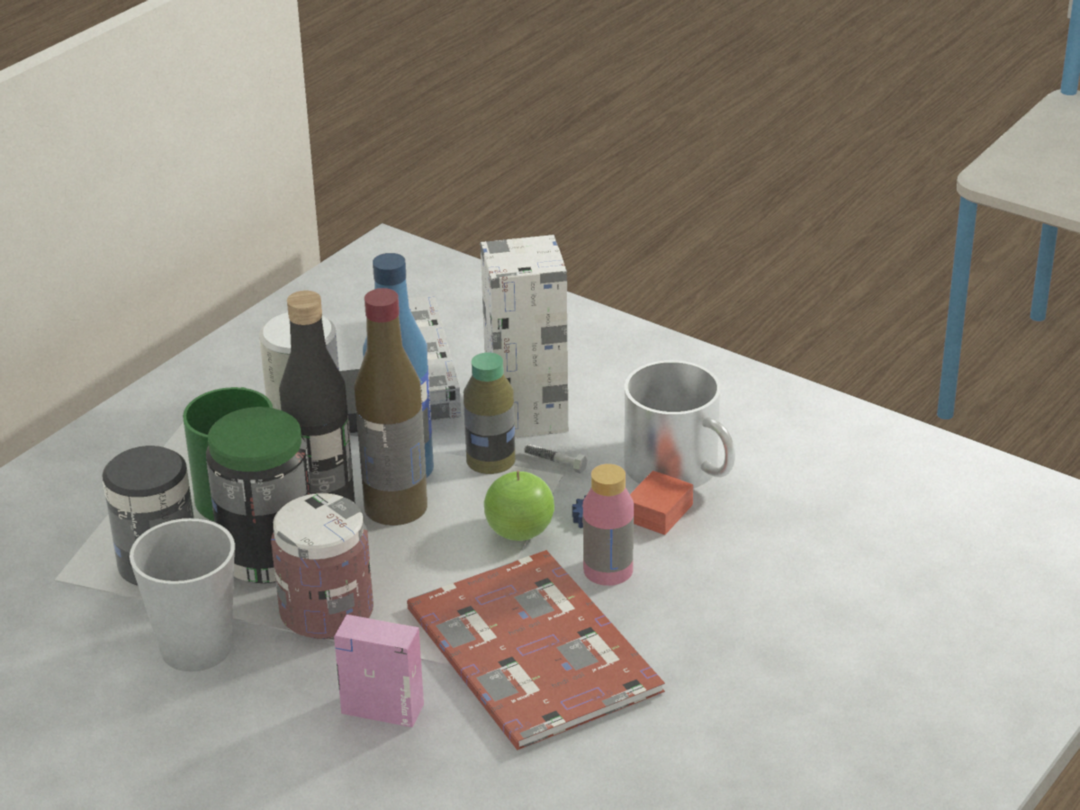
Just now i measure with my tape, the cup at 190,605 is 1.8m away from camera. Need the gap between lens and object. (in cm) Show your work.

Distance from the camera = 180.0 cm (your figure)
No estimate is needed, so the answer is 180.0 cm.
